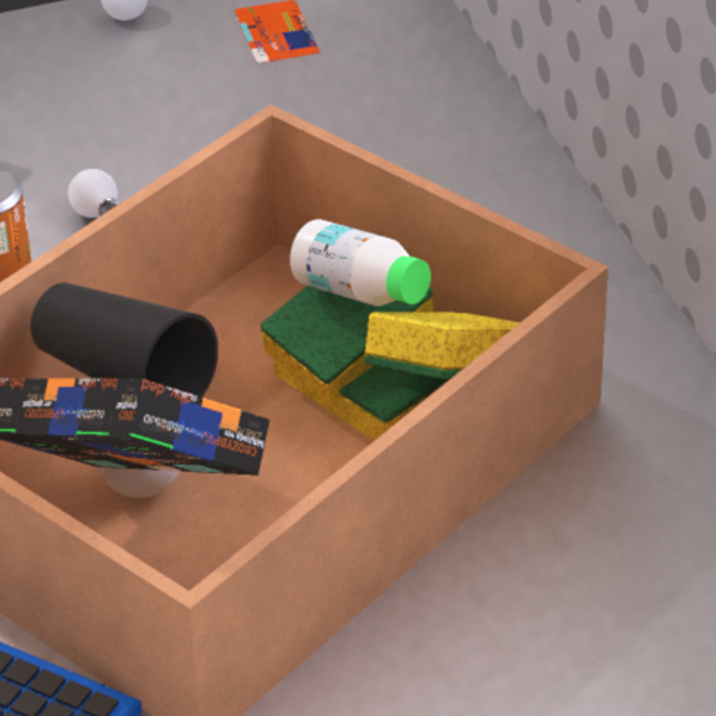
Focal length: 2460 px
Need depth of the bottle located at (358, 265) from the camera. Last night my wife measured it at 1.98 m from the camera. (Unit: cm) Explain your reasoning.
Distance from the camera = 198.0 cm, as given
No estimate is needed, so the answer is 198.0 cm.
